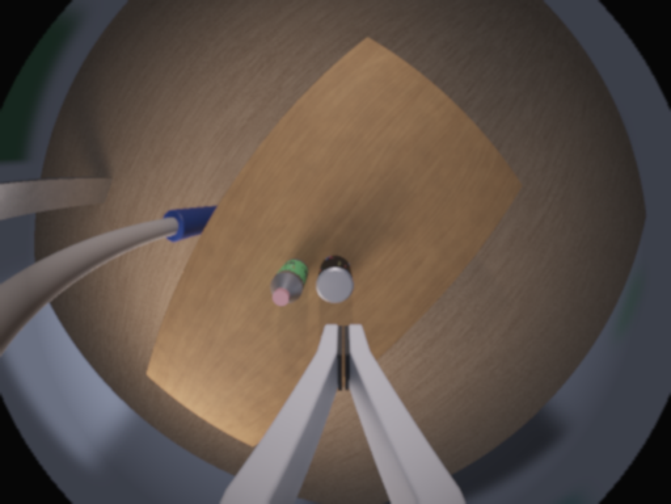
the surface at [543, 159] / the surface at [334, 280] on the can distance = 2093 mm.
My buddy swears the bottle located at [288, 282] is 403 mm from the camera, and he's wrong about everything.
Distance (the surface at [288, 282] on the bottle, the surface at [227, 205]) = 267 mm.
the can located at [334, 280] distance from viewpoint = 433 mm.
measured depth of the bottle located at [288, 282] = 416 mm.
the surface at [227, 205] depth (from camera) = 509 mm.
